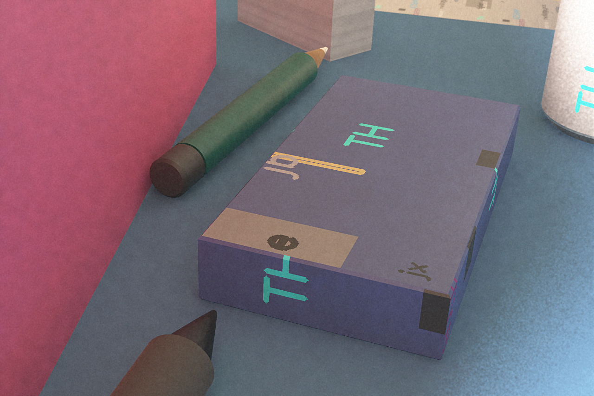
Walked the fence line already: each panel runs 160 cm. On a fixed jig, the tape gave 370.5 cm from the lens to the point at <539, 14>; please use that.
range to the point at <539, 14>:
370.5 cm
